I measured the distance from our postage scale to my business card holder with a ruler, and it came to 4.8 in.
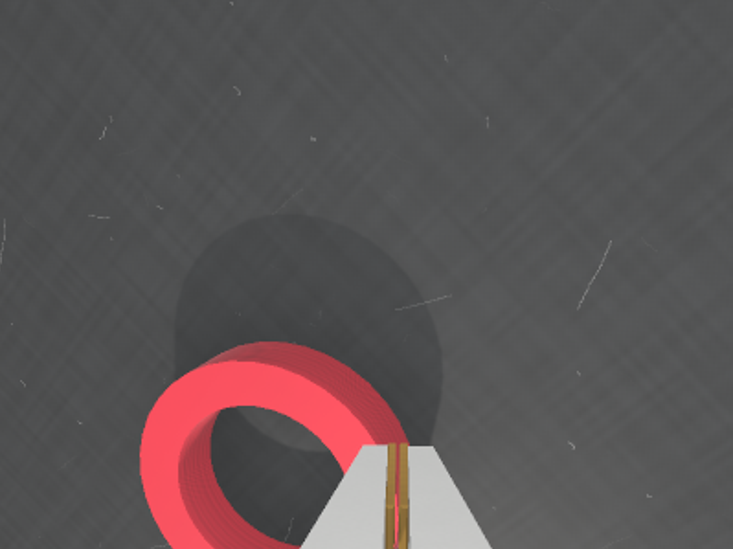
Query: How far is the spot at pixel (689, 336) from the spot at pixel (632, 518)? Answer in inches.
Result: 2.8 in
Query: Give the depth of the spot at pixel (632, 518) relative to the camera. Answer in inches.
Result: 10.2 in
